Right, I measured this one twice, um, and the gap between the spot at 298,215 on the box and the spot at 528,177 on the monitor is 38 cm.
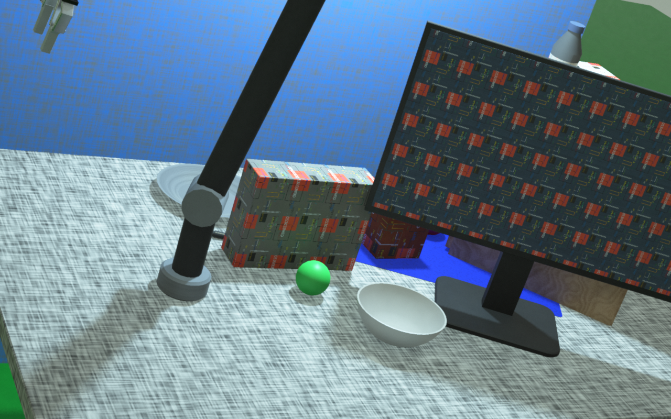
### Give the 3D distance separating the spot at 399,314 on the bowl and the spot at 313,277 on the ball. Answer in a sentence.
I get 16 cm.

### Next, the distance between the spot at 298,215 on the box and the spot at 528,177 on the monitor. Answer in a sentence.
It comes to 38 cm.

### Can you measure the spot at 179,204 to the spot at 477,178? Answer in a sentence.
It comes to 53 cm.

